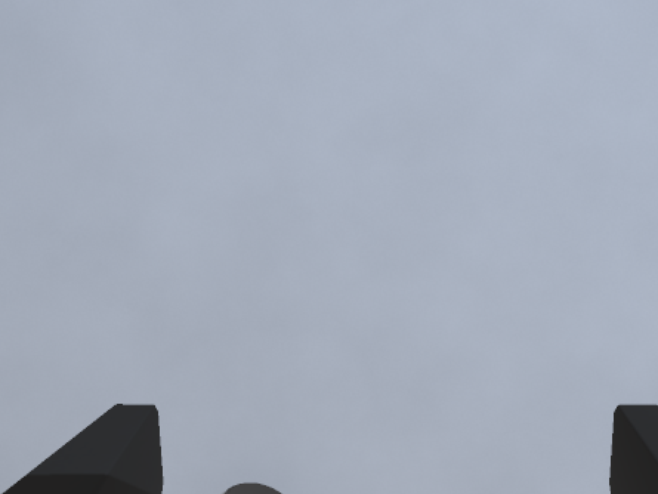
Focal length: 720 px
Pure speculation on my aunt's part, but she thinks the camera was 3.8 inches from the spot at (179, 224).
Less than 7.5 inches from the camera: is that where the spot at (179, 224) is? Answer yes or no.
No
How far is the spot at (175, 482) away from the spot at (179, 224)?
Approximately 4.1 inches
